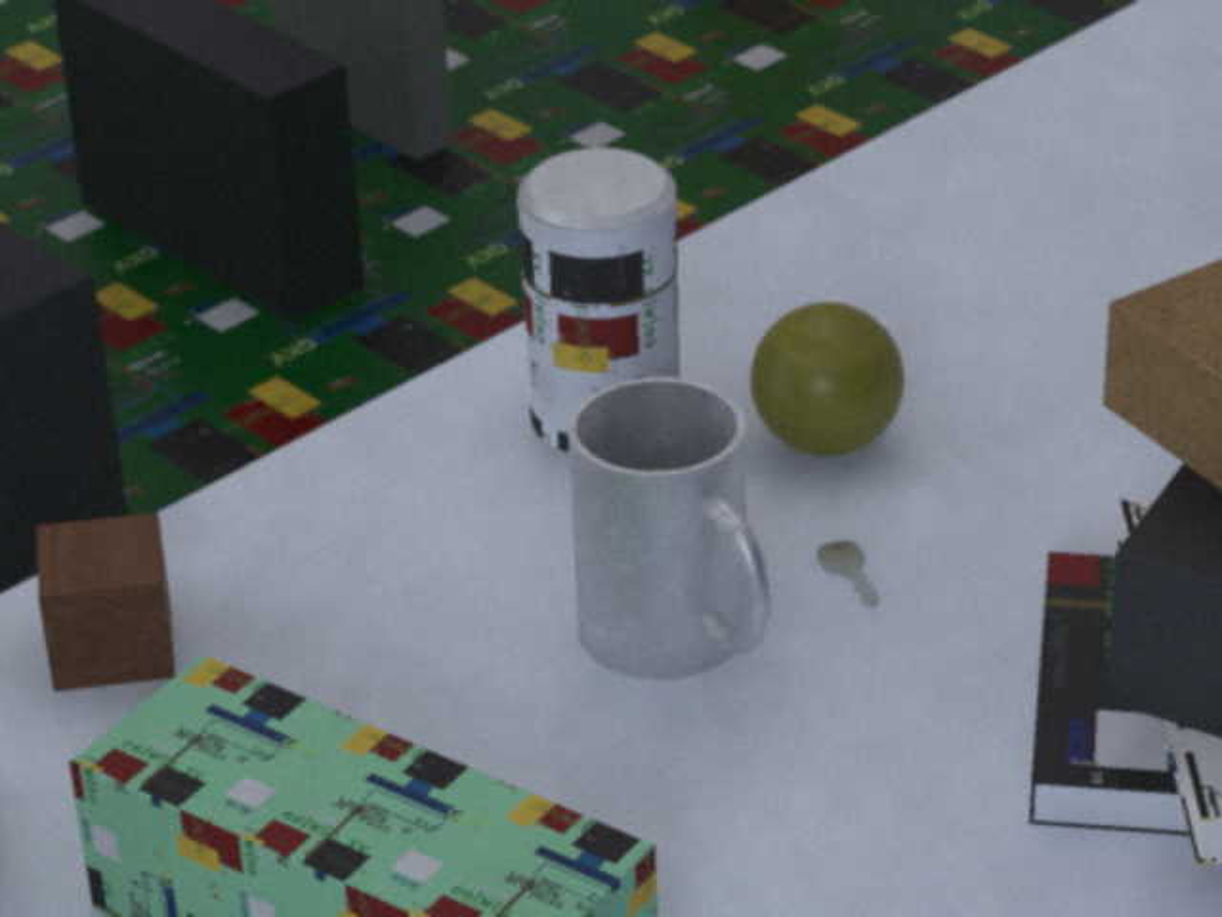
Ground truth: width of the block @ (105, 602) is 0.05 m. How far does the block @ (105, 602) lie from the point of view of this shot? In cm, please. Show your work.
True size = 5.0 cm (given)
Edge pixels: (41, 609), (168, 594)
Size in pixels = √((168 − 41)² + (609 − 594)²) = 128 px
Focal length ≈ 3240 px
Distance = focal length × true size / size in pixels = 3240 × 5.0 / 128 = 126.6 cm
